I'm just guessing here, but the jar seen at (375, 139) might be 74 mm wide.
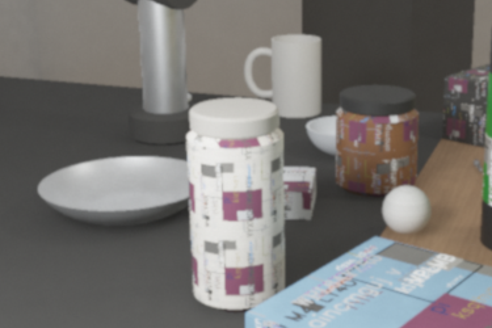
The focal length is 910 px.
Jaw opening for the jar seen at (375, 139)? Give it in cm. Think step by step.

Depth ~ 89.1 cm
Edge pixels: (336, 141), (416, 141)
Size in the image = 416 - 336 = 80 px
True size = depth * size in the image / focal length = 89.1 * 80 / 910 = 7.8 cm
